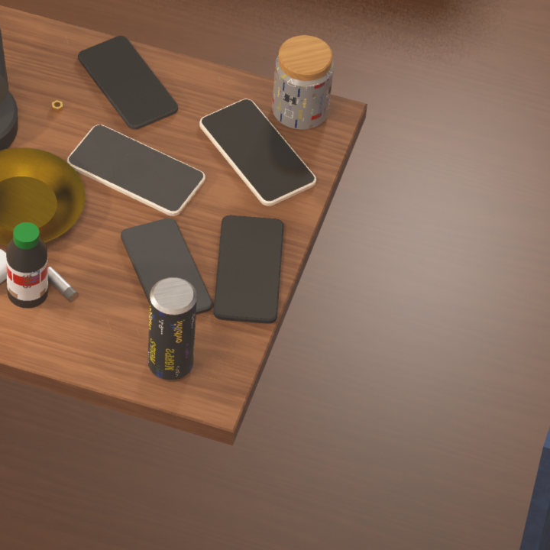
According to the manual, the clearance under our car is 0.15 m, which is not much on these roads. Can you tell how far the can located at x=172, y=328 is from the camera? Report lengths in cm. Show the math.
Real span: about 5.2 cm
Opposite edges: (149, 328), (195, 329)
Span in pixels = sqrt((195 - 149)^2 + (329 - 328)^2) = 46 px
Focal length: about 2790 px
Distance = focal length * real span / span in pixels = 2790 * 5.2 / 46 = 315.4 cm
